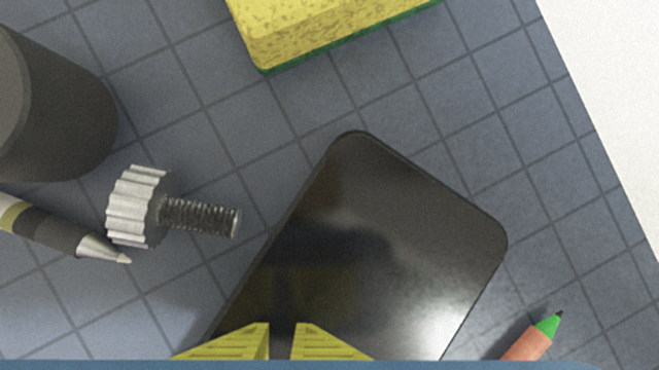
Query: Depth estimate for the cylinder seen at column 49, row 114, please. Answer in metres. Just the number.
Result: 0.08
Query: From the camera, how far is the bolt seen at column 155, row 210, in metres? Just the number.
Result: 0.095
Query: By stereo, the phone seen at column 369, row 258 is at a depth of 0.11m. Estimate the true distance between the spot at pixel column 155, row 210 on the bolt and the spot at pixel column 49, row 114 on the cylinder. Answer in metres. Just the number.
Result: 0.033
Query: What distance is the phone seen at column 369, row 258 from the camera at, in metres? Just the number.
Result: 0.11
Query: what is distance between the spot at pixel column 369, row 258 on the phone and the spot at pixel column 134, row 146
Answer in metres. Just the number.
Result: 0.085
